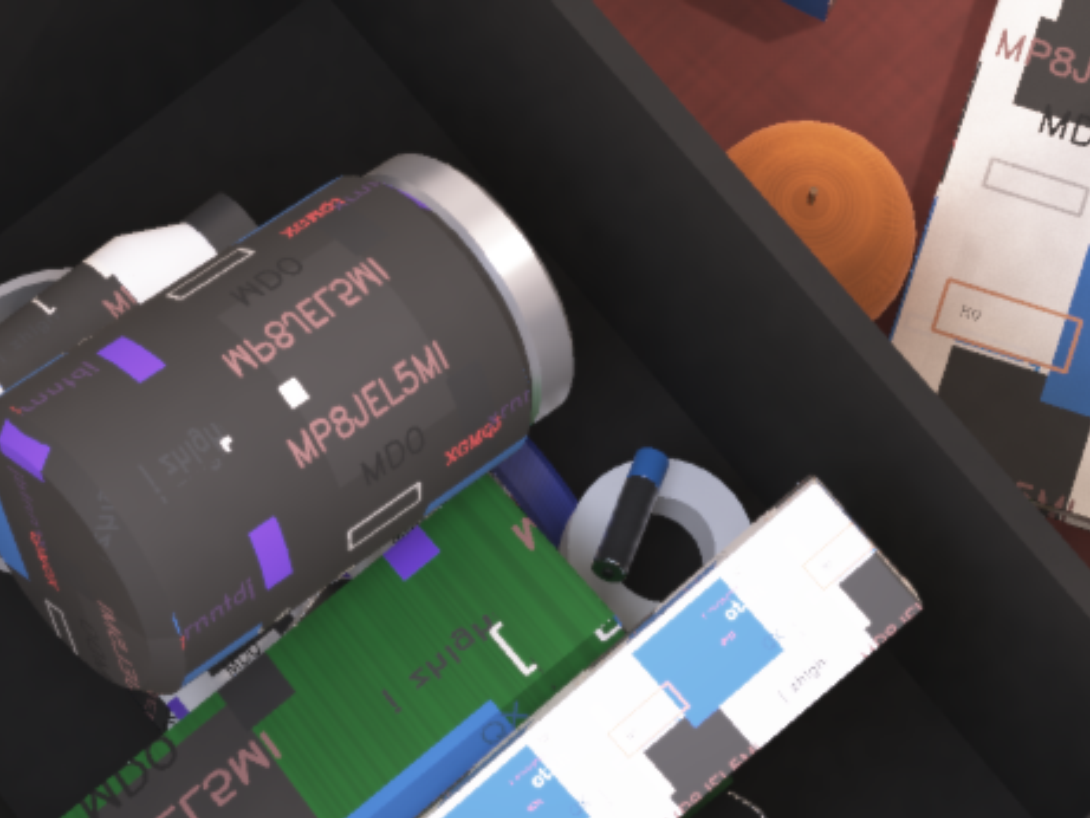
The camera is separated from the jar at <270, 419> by 78.3 centimetres.
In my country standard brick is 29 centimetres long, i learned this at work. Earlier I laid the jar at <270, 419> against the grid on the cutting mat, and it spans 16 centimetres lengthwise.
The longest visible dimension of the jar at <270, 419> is 16 centimetres.
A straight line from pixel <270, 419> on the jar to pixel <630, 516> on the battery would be 18 centimetres long.
